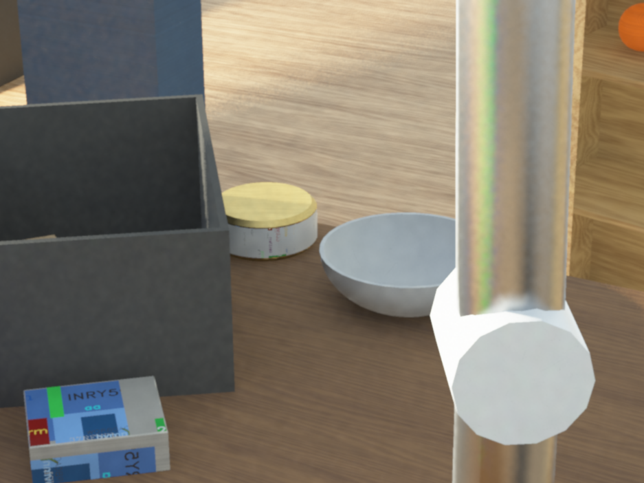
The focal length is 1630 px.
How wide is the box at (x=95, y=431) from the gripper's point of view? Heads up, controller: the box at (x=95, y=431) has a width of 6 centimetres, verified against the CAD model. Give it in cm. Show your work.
Real span: about 6.0 cm (as stated)
Answer: 6.0 cm
